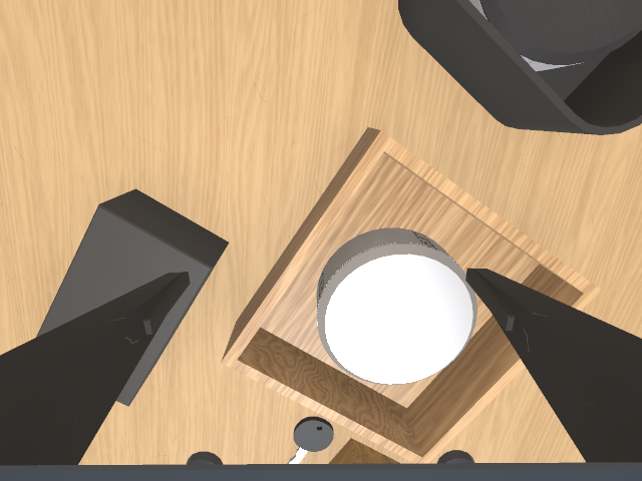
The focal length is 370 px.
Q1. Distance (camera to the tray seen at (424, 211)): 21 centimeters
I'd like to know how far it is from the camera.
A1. Using the given value, 21 centimeters.

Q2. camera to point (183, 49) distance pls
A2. It's 18 centimeters away.

